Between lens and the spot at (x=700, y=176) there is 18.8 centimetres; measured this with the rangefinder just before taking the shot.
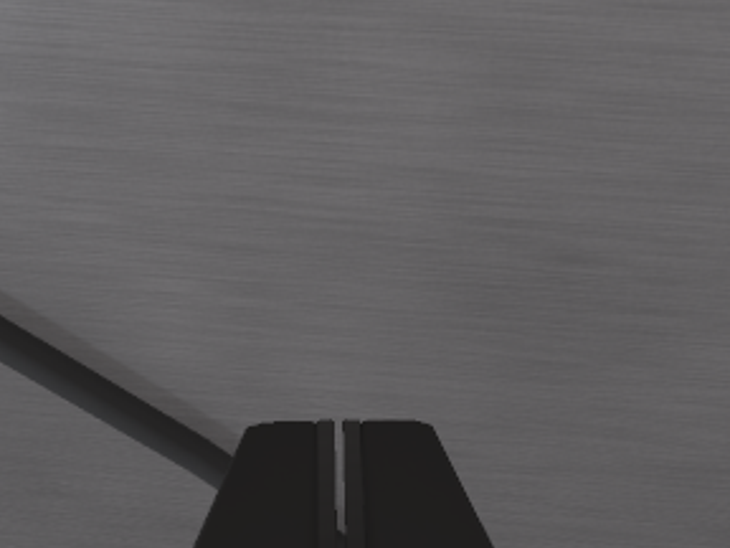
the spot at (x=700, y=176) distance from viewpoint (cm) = 18.8
